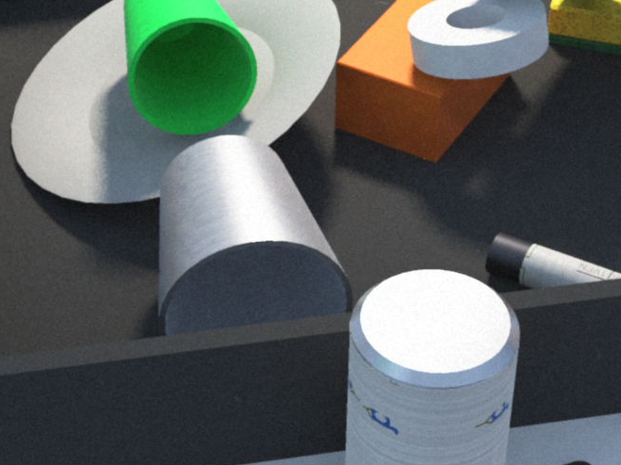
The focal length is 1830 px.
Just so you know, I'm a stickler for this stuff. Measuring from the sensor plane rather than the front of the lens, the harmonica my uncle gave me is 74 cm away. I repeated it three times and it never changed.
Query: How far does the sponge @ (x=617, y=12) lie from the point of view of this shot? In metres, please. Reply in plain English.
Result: The scene depth at the sponge @ (x=617, y=12) is 1.043m.
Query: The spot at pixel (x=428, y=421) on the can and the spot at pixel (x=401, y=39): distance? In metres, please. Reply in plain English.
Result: From the spot at pixel (x=428, y=421) on the can to the spot at pixel (x=401, y=39) it is 0.336m.
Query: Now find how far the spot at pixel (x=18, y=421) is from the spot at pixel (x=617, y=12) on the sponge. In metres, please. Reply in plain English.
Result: The direct distance between the spot at pixel (x=617, y=12) on the sponge and the spot at pixel (x=18, y=421) works out to 0.451m.
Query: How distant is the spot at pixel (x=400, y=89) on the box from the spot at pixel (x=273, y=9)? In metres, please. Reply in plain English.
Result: Measured point to point, the spot at pixel (x=400, y=89) on the box and the spot at pixel (x=273, y=9) are 0.092m apart.
